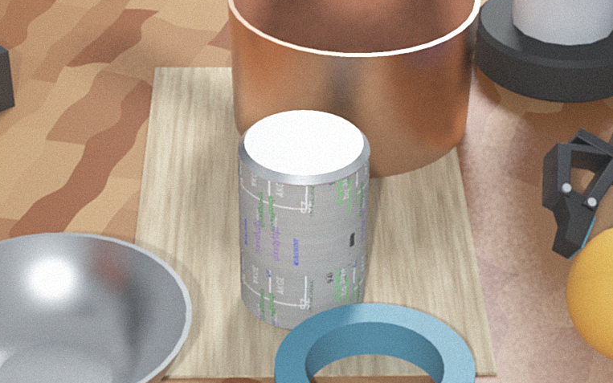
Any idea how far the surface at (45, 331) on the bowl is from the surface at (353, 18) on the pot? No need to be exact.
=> approx. 38 centimetres
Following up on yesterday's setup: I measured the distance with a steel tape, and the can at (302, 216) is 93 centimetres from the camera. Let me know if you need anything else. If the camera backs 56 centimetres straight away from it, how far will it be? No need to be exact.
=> 149 centimetres
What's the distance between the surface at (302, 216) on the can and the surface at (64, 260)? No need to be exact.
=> approx. 16 centimetres
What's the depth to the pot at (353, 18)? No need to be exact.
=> approx. 126 centimetres
